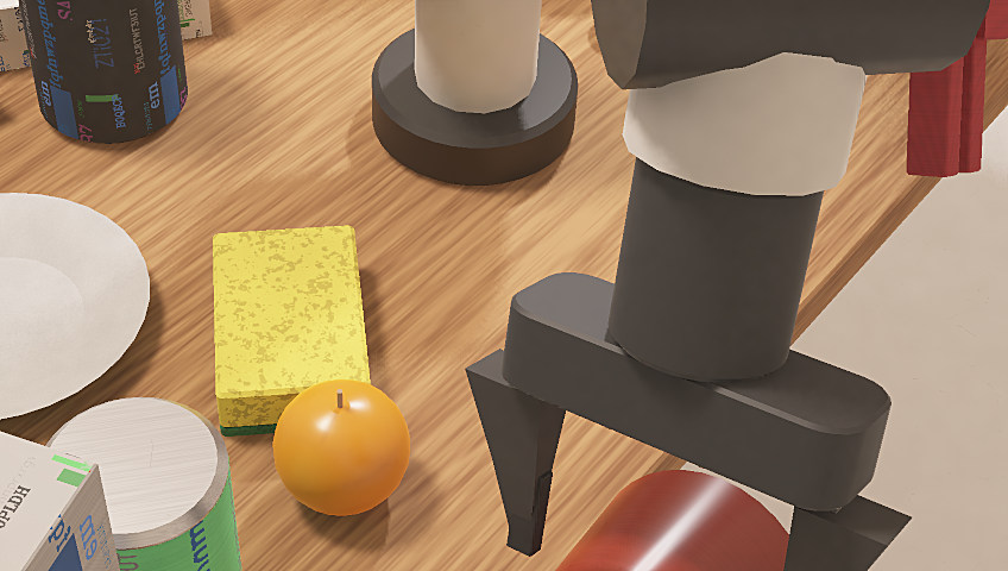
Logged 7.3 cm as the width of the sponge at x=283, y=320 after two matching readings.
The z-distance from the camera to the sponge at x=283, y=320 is 84.4 cm.
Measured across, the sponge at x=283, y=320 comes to 7.3 cm.
